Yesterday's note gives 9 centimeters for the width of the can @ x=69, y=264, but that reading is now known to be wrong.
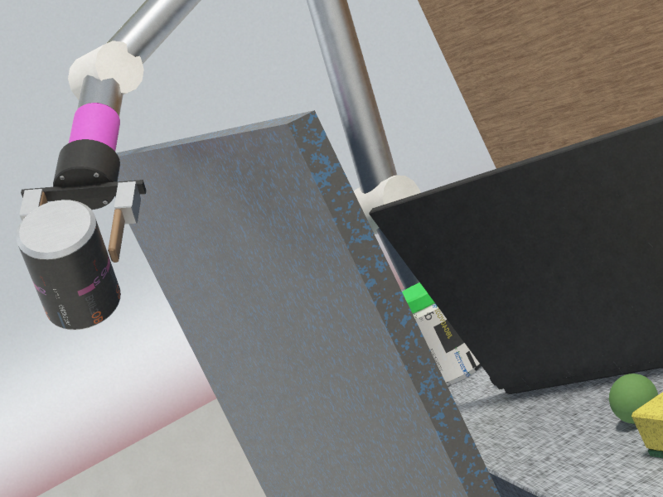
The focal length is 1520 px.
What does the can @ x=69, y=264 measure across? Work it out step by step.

Distance from the camera ≈ 140.7 cm
Endpoints: (31, 278), (107, 251)
Size in pixels = √((107 − 31)² + (278 − 251)²) = 81 px
Actual size = distance from the camera × size in pixels / focal length = 140.7 × 81 / 1520 = 7.5 cm
